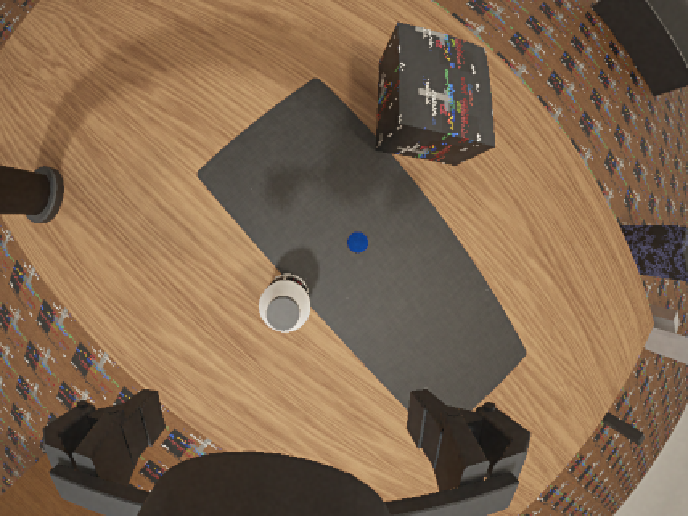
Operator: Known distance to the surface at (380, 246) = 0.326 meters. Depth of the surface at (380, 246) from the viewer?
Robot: That's given as 0.326 meters.
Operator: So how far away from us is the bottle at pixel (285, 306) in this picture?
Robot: 0.226 meters.
